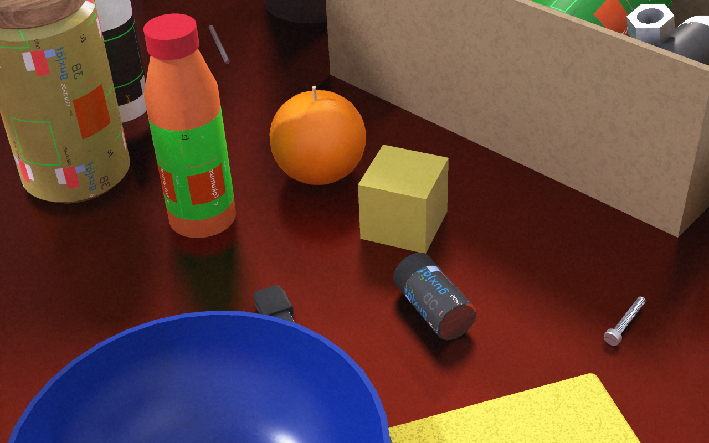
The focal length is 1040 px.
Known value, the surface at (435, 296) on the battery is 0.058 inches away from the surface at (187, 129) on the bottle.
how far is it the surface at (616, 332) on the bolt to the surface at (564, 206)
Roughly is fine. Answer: Around 5 inches
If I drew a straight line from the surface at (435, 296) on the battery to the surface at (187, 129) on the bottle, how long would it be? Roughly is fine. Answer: It looks closer to 7 inches, so I'd double-check that 0.058 inches.
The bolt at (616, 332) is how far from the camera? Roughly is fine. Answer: Around 23 inches
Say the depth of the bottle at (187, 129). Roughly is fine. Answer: Around 24 inches
